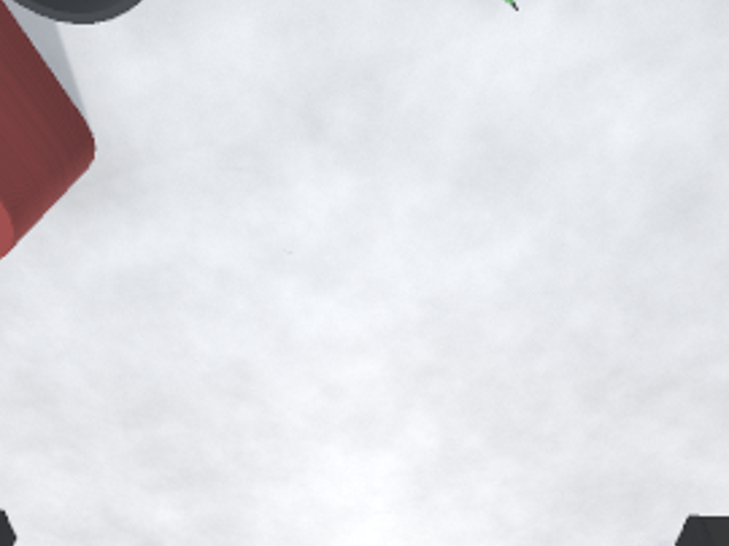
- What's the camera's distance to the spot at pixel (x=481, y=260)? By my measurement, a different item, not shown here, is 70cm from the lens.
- ~34.9cm
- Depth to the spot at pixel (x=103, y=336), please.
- ~37.5cm
